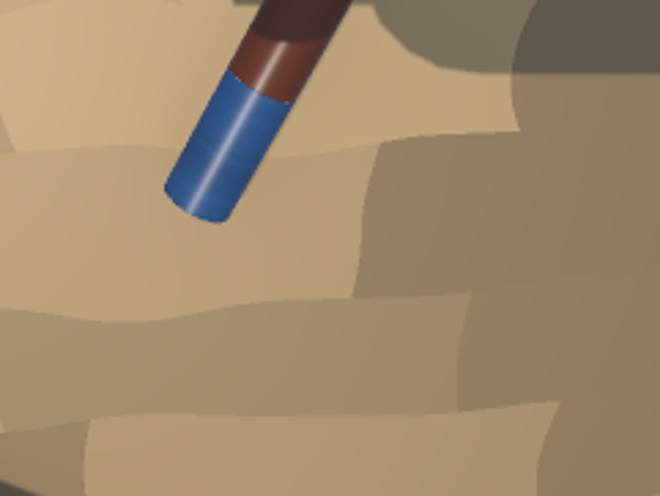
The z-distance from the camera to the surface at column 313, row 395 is 10 inches.
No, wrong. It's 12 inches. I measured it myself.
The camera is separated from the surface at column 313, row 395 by 12 inches.
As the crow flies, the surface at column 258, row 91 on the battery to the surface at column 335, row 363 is 3 inches.
